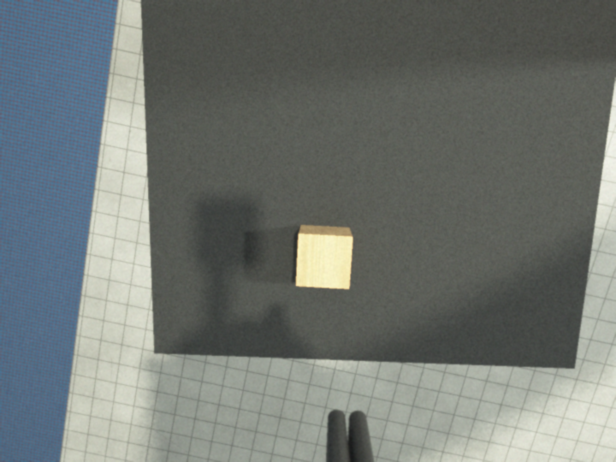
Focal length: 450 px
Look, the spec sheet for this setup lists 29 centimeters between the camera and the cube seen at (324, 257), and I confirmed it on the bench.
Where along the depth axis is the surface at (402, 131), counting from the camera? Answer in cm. 30.8 centimeters.
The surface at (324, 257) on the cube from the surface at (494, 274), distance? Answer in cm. 12.8 centimeters.
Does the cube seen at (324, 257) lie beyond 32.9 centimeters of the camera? No.
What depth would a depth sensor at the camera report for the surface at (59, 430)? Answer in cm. 93.8 centimeters.
